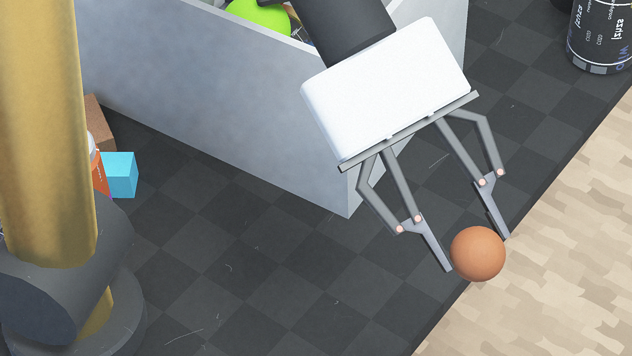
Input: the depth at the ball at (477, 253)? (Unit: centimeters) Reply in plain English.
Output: It's about 78 cm away.
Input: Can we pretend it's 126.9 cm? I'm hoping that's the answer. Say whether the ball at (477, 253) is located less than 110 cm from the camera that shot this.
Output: yes
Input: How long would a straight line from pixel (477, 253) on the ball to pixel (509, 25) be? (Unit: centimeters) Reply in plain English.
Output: About 66.1 cm.
